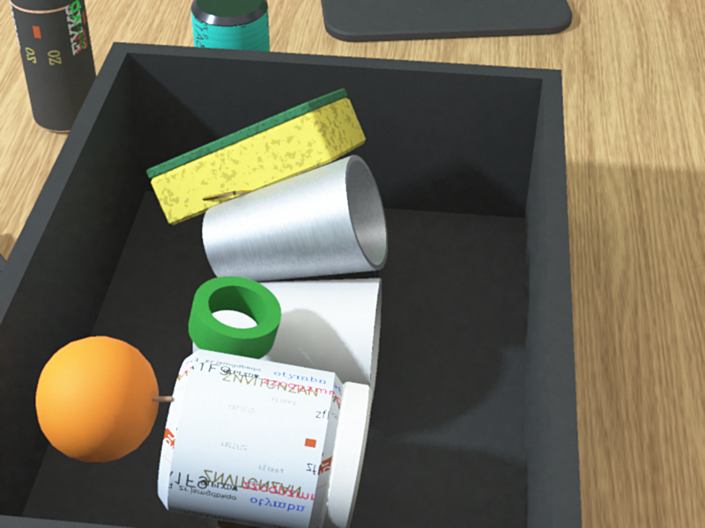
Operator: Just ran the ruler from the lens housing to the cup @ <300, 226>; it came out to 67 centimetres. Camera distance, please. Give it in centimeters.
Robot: 67 cm
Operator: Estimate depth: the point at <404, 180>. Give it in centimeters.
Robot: about 84.7 cm
